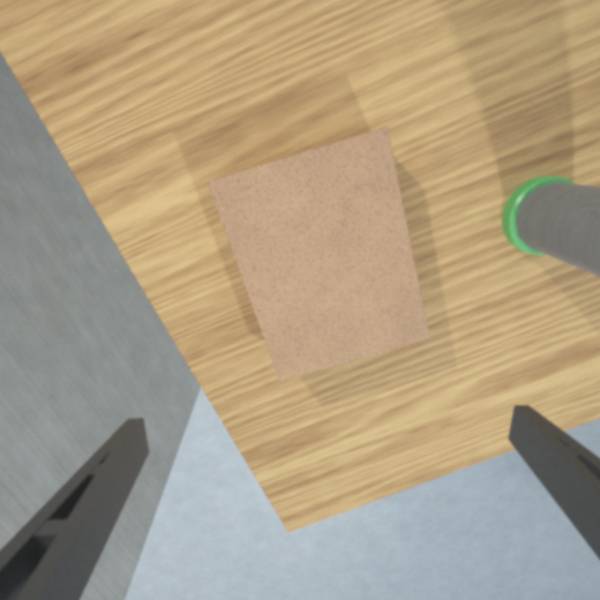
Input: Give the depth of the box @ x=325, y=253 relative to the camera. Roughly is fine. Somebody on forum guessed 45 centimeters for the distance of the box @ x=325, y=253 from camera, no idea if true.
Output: 40 centimeters
